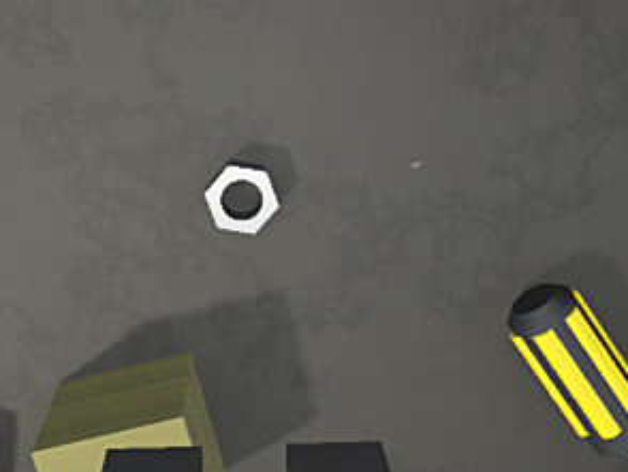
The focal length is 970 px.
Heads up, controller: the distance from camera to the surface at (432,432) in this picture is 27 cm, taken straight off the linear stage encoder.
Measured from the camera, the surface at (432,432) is 27 cm away.
